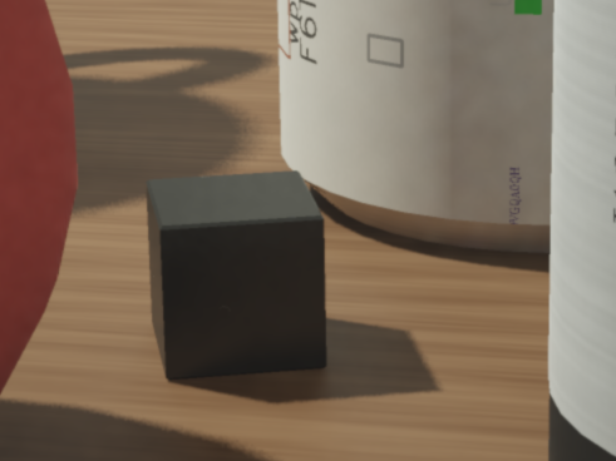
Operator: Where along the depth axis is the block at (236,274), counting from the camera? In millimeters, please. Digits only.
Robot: 258
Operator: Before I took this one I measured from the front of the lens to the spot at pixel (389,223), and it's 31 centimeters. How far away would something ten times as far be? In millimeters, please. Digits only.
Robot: 3100
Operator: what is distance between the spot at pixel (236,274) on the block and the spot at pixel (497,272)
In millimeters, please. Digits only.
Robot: 50
